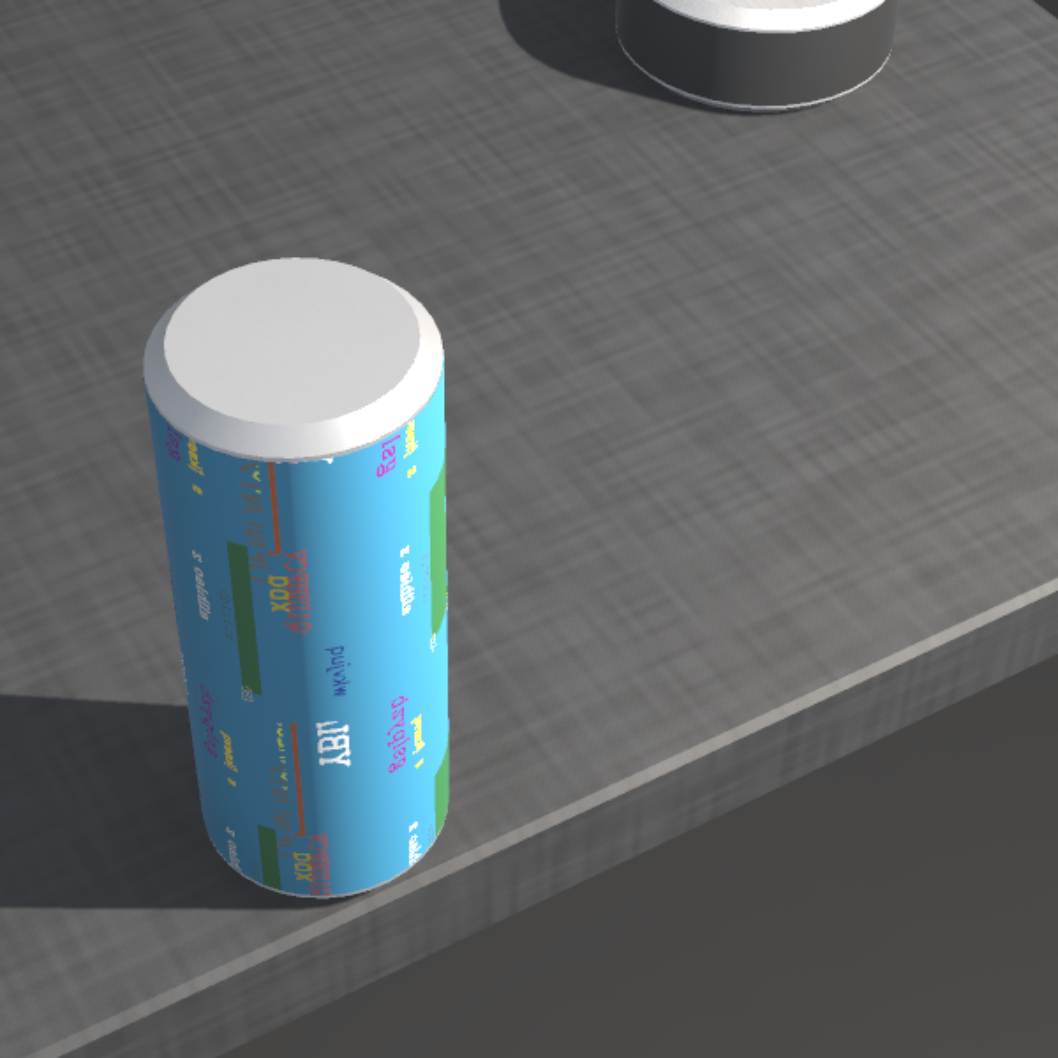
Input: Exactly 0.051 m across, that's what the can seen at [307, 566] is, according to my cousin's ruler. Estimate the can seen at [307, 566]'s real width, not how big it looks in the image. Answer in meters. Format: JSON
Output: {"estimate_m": 0.051}
